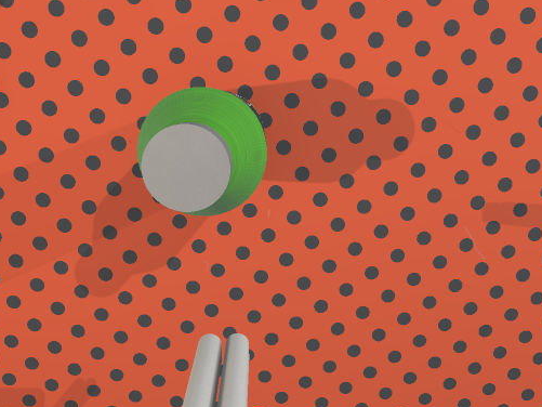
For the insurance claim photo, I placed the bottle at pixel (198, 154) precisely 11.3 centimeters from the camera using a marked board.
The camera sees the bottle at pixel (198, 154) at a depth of 11.3 centimeters.
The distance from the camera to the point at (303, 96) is 21.7 centimeters.
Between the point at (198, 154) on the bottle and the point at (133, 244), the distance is 13.2 centimeters.
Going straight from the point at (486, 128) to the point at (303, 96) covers 8.8 centimeters.
